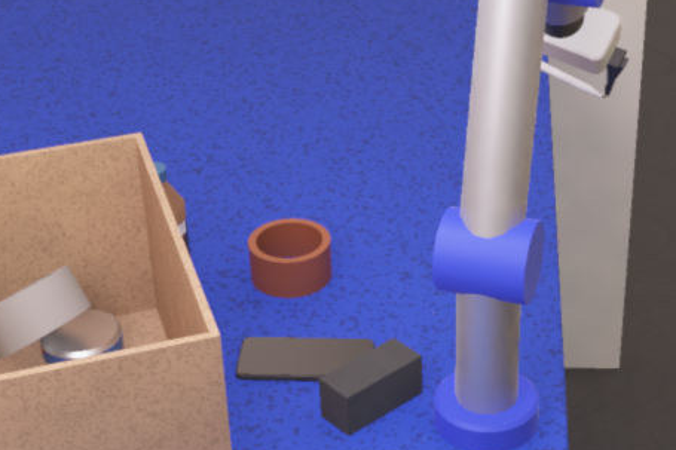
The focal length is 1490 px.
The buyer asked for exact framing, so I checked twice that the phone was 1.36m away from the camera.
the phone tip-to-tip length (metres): 0.11
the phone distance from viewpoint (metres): 1.36
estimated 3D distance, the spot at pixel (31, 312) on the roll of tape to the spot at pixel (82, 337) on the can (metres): 0.09
